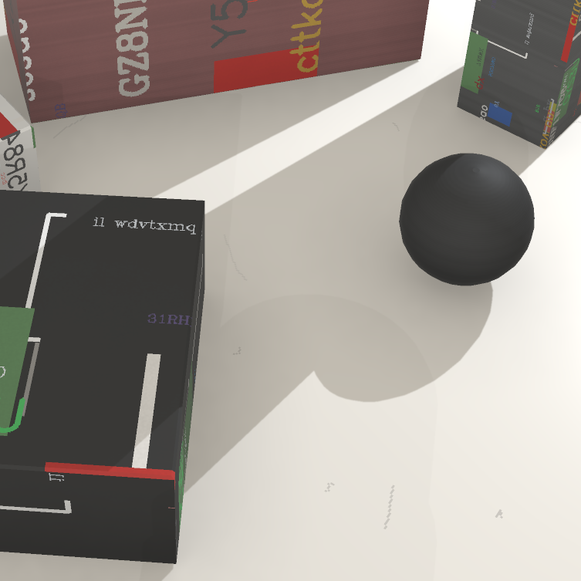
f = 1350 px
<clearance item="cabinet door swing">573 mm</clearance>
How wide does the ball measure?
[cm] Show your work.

Distance: about 42.6 cm
Edge pixels: (407, 189), (526, 248)
Size in the image = sqrt((526 - 407)^2 + (248 - 189)^2) = 133 px
Physical size = distance * size in the image / focal length = 42.6 * 133 / 1350 = 4.2 cm
